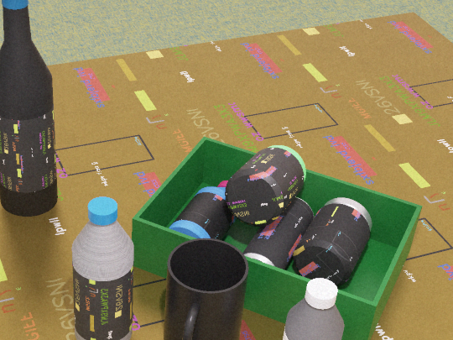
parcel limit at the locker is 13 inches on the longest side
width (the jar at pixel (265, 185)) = 3 inches
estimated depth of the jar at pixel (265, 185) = 41 inches
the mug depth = 36 inches
